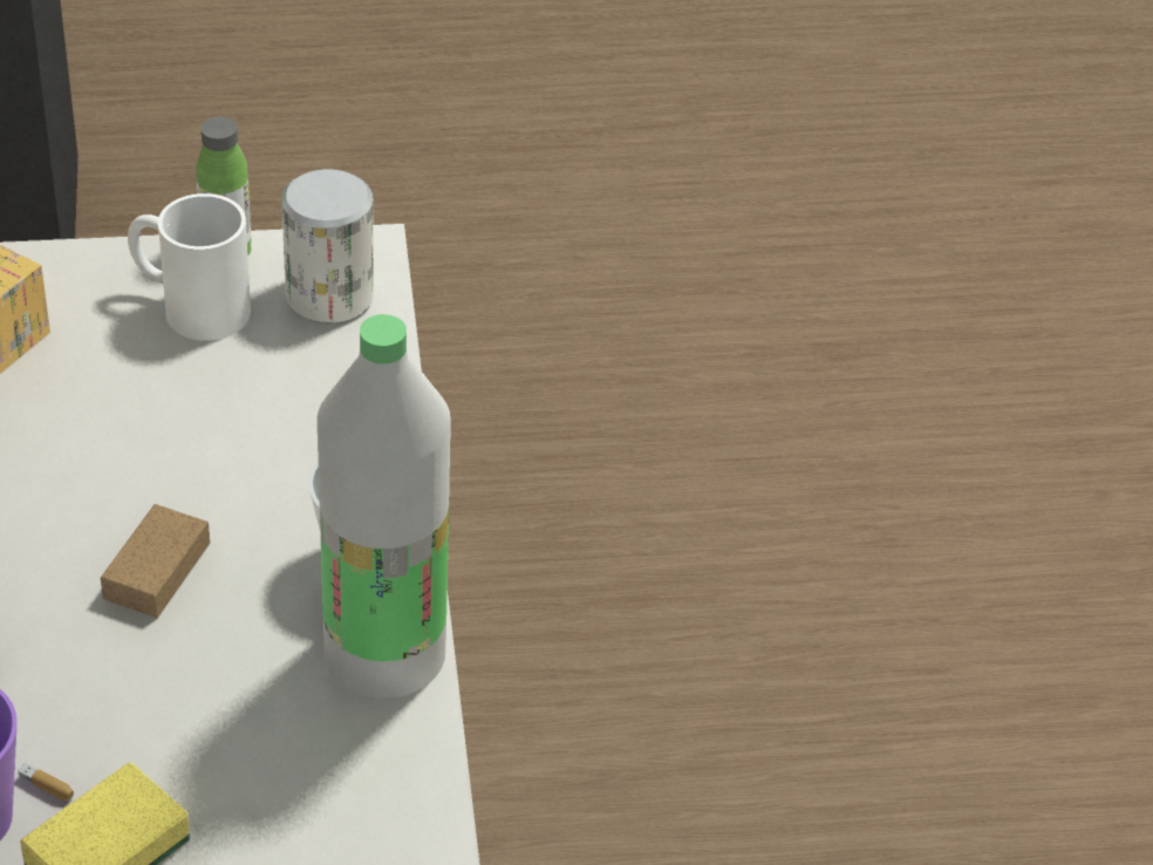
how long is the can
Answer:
Around 0.13 meters.
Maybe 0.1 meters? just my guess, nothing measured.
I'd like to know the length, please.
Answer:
Around 0.13 meters.
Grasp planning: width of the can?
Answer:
Around 0.07 meters.
